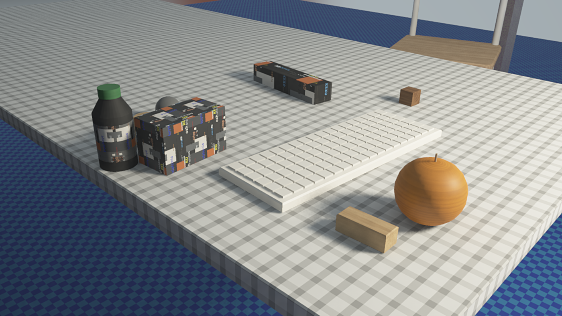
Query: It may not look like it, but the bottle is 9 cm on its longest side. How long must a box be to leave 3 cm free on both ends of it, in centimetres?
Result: 15
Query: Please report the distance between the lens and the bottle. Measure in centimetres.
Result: 49.9
